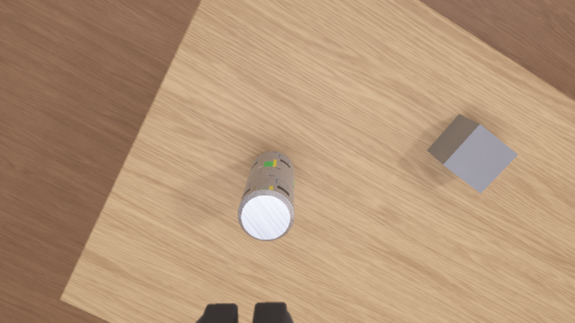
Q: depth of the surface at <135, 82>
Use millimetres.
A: Around 1218 millimeters
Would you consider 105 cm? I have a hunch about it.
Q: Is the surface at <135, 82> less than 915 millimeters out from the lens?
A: No
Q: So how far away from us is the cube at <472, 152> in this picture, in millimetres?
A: Around 432 millimeters
